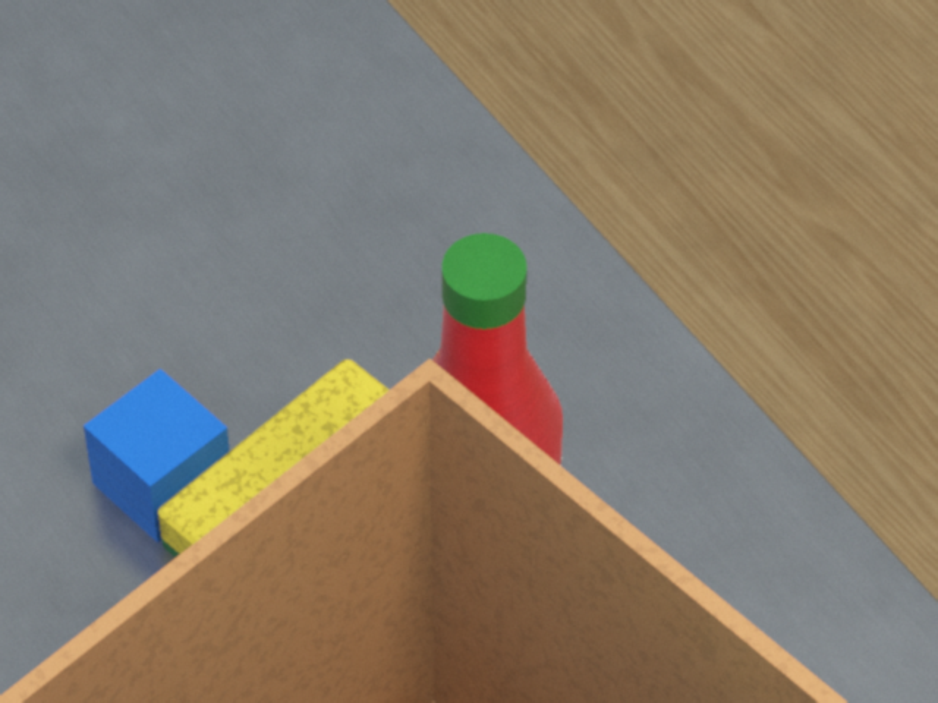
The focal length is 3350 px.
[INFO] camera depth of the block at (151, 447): 1.36m
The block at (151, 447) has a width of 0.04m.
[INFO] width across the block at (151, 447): 0.04m
